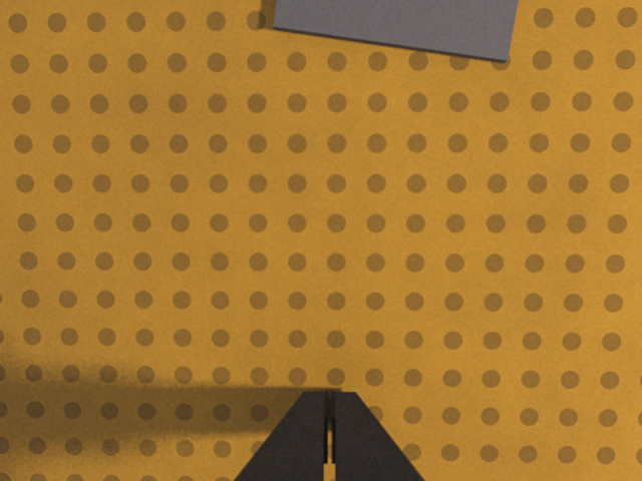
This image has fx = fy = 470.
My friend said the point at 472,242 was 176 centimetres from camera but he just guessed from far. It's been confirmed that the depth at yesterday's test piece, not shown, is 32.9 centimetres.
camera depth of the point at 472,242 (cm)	13.2
